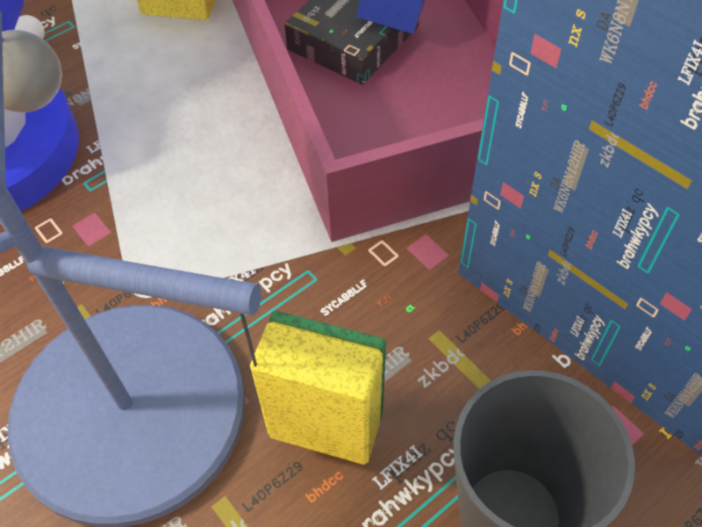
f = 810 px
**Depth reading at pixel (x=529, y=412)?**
16.7 inches.

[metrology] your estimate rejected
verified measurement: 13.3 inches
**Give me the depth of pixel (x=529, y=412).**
13.3 inches.

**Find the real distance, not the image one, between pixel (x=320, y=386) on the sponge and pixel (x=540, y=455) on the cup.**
4.6 inches.

